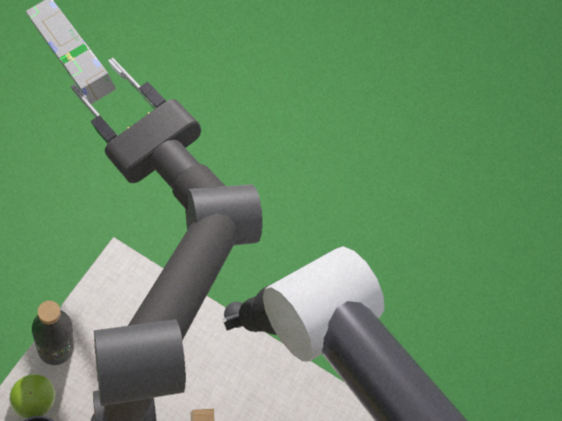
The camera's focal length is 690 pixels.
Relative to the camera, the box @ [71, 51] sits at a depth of 99.9cm.
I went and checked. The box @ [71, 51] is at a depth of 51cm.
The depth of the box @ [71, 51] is 51cm.
